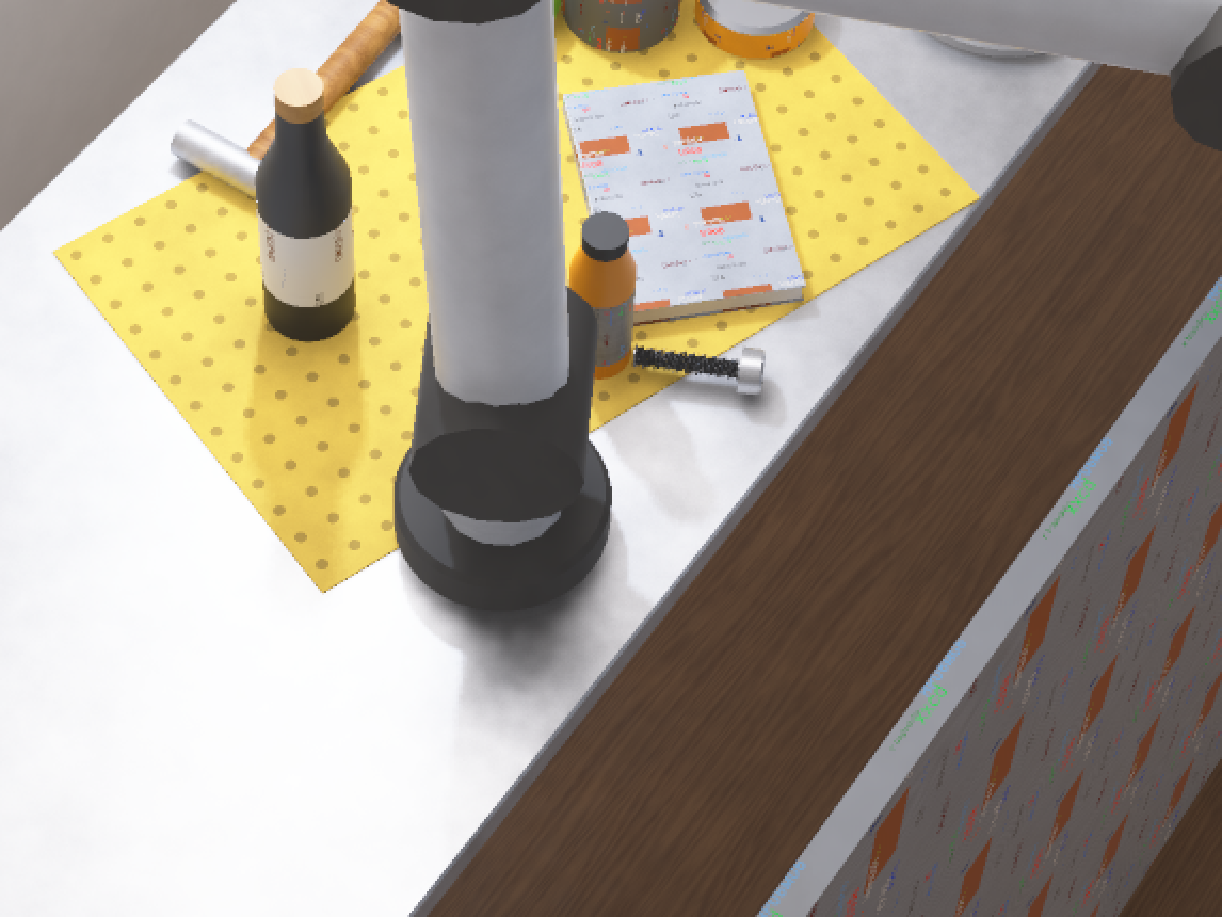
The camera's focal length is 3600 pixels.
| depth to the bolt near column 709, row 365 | 7.7 feet |
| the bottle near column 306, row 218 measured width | 0.2 feet |
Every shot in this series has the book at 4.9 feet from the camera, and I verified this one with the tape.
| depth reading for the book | 4.9 feet |
